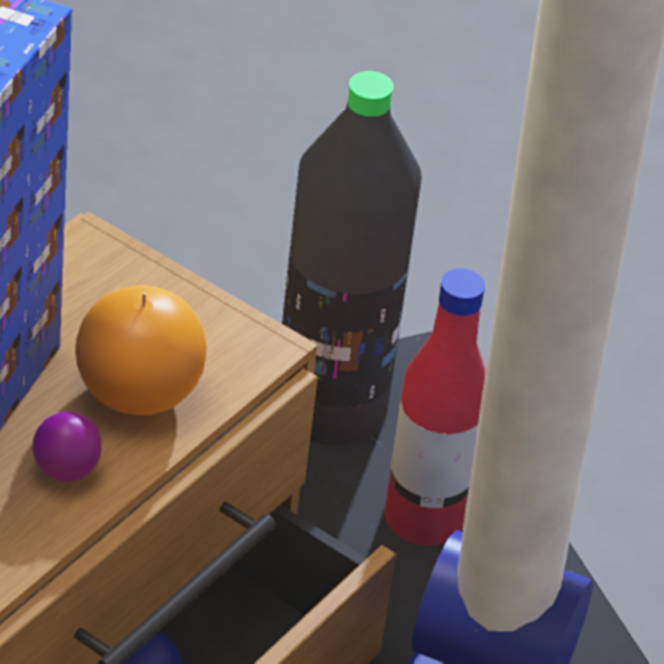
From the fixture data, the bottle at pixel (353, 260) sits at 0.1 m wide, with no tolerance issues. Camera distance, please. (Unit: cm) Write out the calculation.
Physical size ≈ 10.0 cm (your figure)
Edges: (290, 250), (407, 266)
Apparent size = √((407 − 290)² + (266 − 250)²) = 118 px
Focal length ≈ 2730 px
Depth = focal length × physical size / apparent size = 2730 × 10.0 / 118 = 231.4 cm
